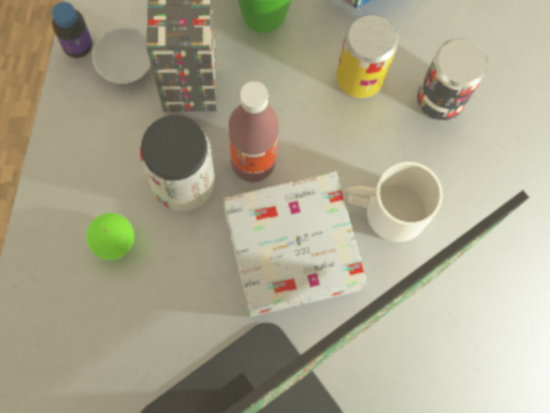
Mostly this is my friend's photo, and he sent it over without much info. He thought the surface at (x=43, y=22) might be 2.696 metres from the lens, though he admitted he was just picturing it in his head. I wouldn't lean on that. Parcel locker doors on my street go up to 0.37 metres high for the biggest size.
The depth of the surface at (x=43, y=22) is 2.111 metres.
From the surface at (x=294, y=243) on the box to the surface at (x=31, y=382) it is 0.376 metres.
